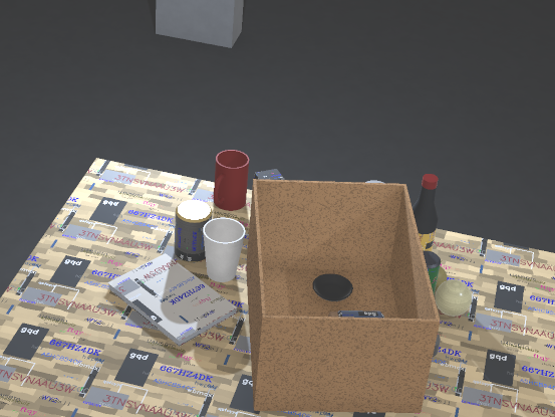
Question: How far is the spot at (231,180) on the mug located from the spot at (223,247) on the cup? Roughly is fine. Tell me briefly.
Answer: Somewhere around 25 centimeters.

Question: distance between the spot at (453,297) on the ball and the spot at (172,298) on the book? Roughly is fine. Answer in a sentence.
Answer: I'd say 55 centimeters.

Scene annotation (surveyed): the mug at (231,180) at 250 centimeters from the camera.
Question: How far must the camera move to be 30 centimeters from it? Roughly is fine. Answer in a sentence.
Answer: It works out to 220 centimeters.

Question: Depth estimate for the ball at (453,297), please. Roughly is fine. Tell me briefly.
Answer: 228 centimeters.

